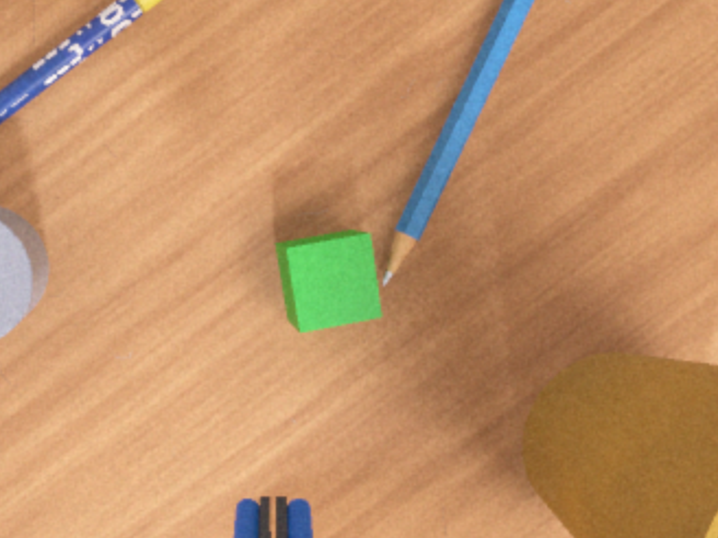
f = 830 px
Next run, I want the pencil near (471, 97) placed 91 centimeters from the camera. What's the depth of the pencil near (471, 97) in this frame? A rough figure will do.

Estimated at 26 centimeters.

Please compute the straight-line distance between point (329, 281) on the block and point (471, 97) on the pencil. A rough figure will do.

My estimate is 7 centimeters.

